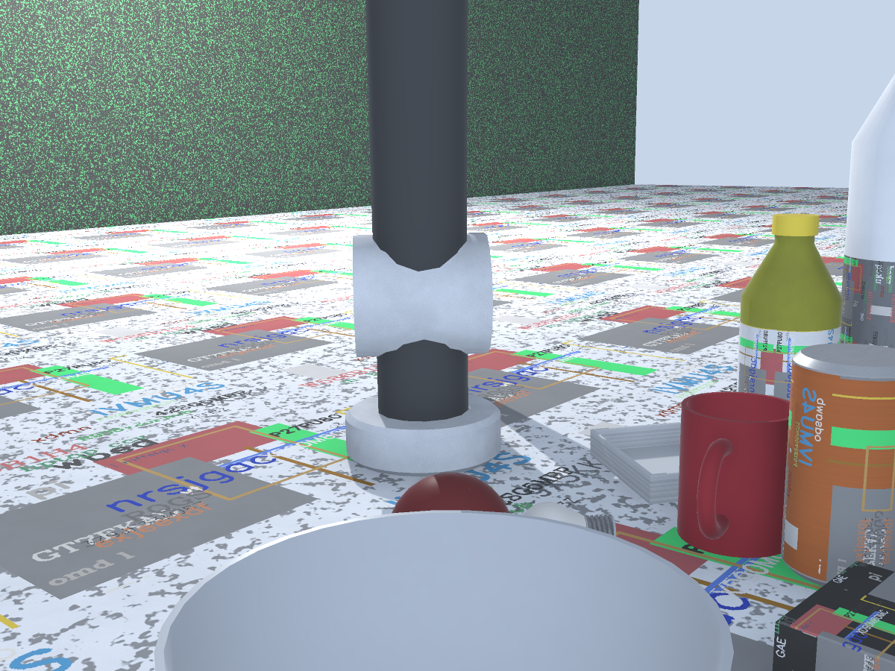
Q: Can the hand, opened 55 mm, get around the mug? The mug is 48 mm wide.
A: Yes
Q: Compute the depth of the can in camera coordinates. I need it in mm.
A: 396 mm
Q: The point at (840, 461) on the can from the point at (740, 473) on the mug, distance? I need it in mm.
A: 50 mm
